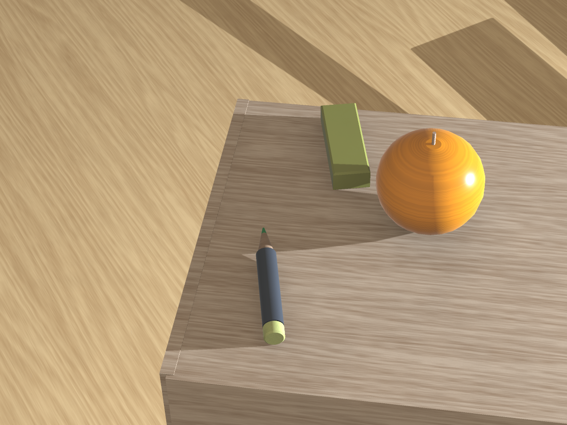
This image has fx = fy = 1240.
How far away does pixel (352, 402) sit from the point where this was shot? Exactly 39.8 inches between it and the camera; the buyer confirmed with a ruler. 39.8 inches
